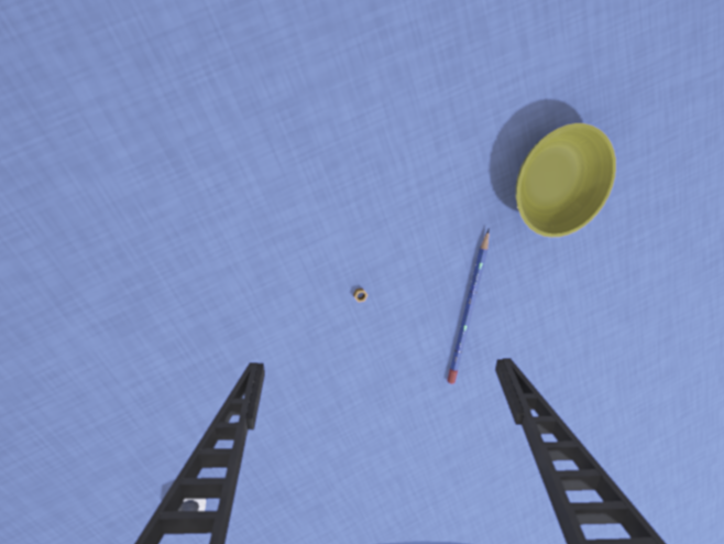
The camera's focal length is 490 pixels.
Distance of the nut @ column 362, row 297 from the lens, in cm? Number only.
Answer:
38.2
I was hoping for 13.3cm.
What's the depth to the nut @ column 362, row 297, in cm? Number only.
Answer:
38.2
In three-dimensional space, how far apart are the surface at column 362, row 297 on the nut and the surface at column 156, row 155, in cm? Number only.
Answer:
17.7
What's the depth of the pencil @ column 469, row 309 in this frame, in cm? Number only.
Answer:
41.2
